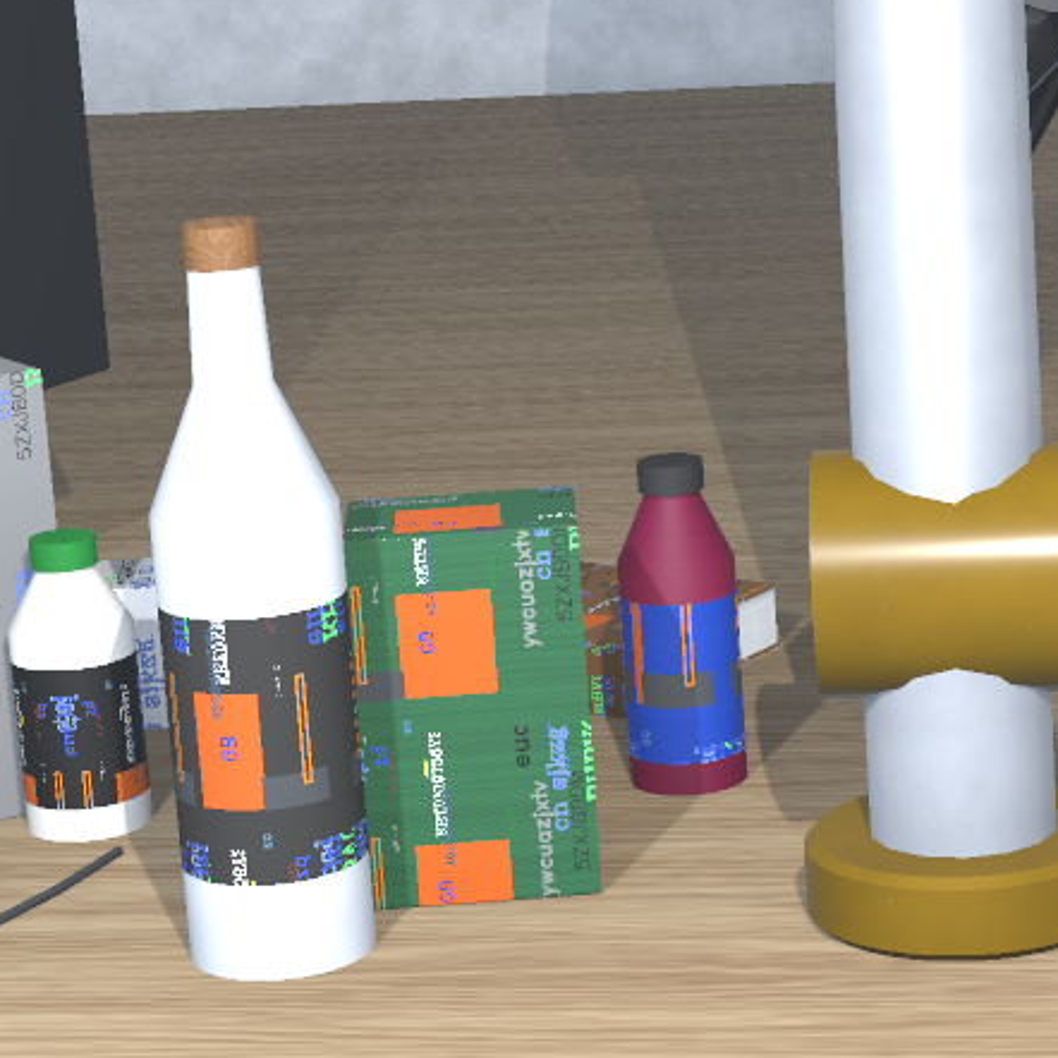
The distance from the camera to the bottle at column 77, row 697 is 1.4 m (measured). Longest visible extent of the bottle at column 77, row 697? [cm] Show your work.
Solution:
Distance from the camera = 140.0 cm (as stated)
Endpoints: (60, 529), (91, 838)
Size in pixels = √((91 − 60)² + (838 − 529)²) = 311 px
Focal length ≈ 3780 px
Physical size = distance from the camera × size in pixels ÷ focal length = 140.0 × 311 ÷ 3780 = 11.5 cm
